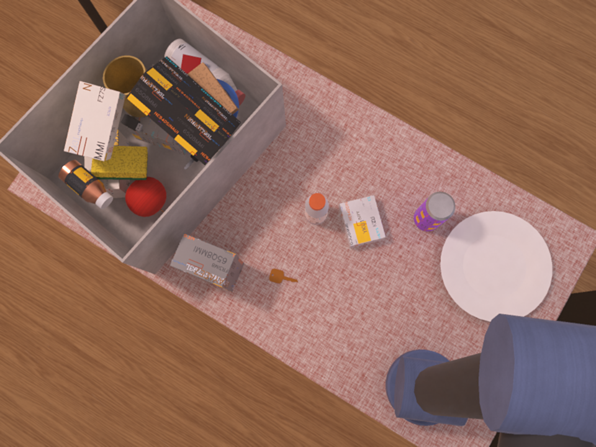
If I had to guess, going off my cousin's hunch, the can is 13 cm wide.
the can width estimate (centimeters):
4.9
